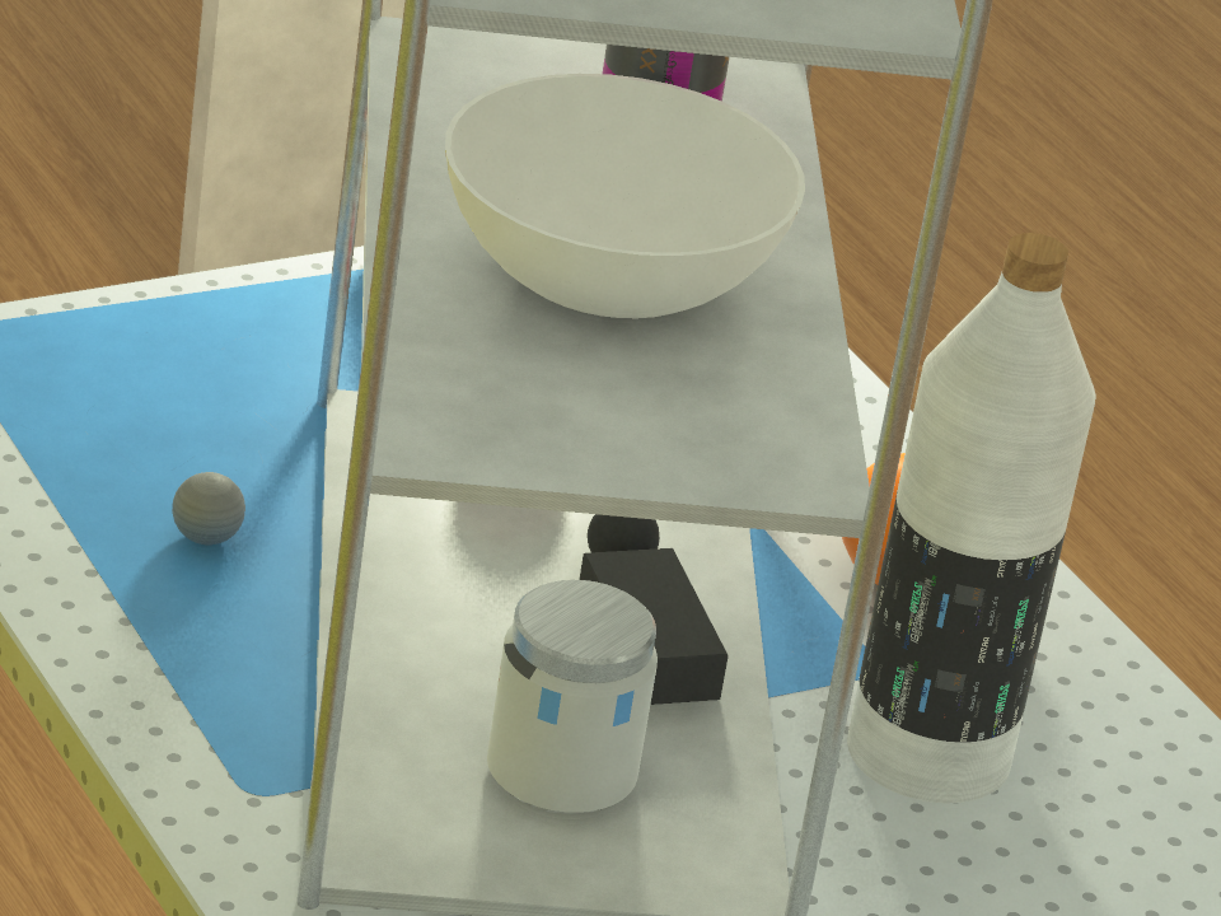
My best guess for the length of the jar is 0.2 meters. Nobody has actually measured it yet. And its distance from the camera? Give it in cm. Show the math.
Real size: about 11.7 cm
Edges: (556, 811), (591, 581)
Size in the image = sqrt((591 - 556)^2 + (811 - 581)^2) = 233 px
Focal length: about 4300 px
Depth = focal length * real size / size in the image = 4300 * 11.7 / 233 = 215.9 cm
